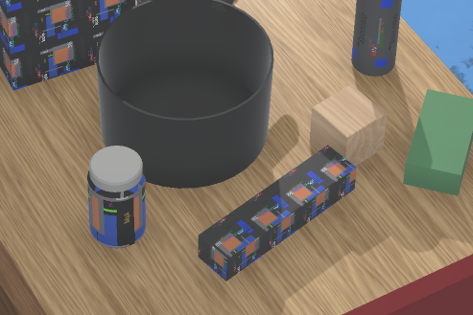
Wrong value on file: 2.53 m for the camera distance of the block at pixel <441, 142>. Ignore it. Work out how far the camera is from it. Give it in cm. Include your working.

True size ≈ 6.5 cm
Opposite edges: (414, 134), (469, 149)
Size in pixels = √((469 − 414)² + (149 − 134)²) = 57 px
Focal length ≈ 1940 px
Distance from the camera = focal length × true size / size in pixels = 1940 × 6.5 / 57 = 221.2 cm
